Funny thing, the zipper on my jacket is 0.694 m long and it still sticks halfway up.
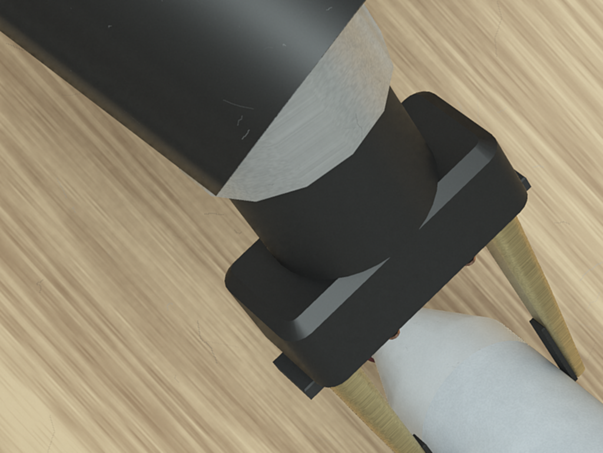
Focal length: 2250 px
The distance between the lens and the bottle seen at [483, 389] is 0.786 m.
